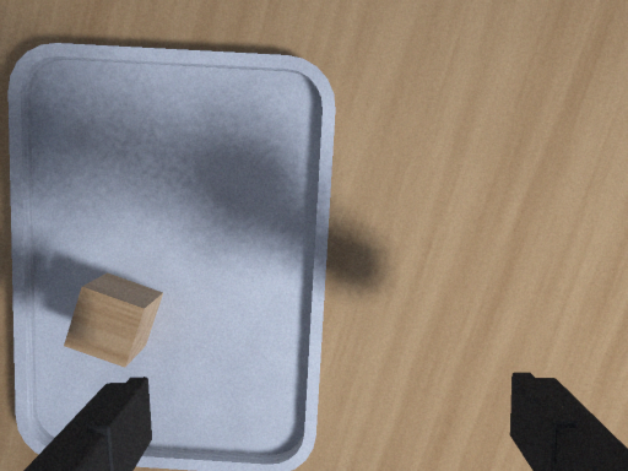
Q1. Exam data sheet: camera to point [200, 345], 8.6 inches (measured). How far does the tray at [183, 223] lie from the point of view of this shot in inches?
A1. 8.3 inches

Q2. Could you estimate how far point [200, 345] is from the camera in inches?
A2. 8.6 inches

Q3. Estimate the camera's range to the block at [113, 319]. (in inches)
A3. 7.6 inches

